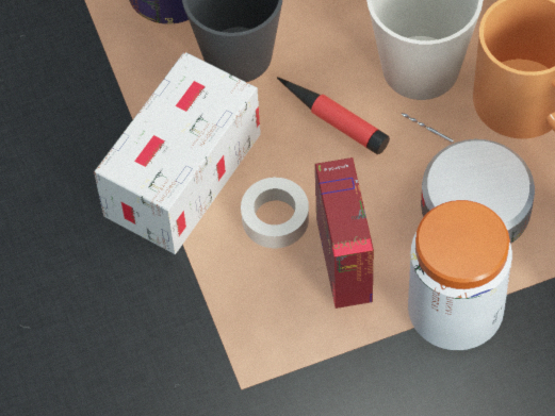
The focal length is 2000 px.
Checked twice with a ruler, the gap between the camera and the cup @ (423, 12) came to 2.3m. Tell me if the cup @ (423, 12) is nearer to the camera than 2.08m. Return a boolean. false
